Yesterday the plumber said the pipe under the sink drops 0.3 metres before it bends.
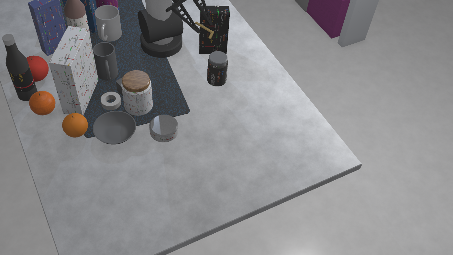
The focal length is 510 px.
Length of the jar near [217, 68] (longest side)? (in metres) Along its longest axis, the jar near [217, 68] measures 0.1 metres.
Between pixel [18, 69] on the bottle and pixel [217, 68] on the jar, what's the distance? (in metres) Measured in 3D, the distance from pixel [18, 69] on the bottle to pixel [217, 68] on the jar is 0.6 metres.
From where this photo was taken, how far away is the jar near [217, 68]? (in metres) The distance between the lens and the jar near [217, 68] is 1.6 metres.
